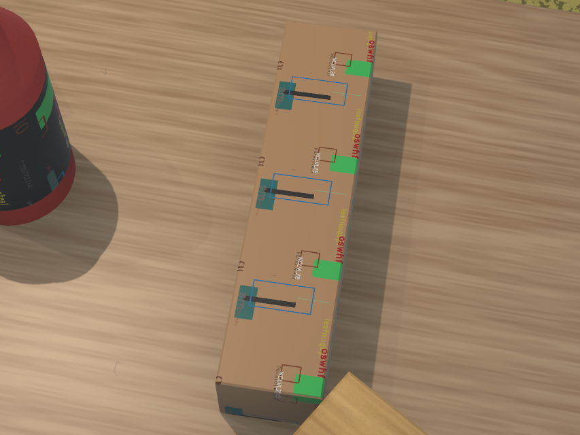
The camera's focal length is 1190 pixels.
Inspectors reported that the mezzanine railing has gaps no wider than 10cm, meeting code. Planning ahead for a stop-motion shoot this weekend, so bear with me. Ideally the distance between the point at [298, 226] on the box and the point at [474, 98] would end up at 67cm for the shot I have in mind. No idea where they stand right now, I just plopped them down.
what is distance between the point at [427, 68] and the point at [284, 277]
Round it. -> Close to 16cm.
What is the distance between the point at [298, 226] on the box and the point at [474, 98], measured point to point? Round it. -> 13cm or so.
